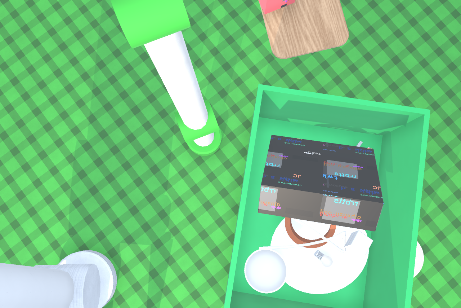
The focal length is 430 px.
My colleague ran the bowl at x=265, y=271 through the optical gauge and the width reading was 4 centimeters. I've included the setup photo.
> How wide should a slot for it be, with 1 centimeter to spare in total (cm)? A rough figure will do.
That would be 5 centimeters.
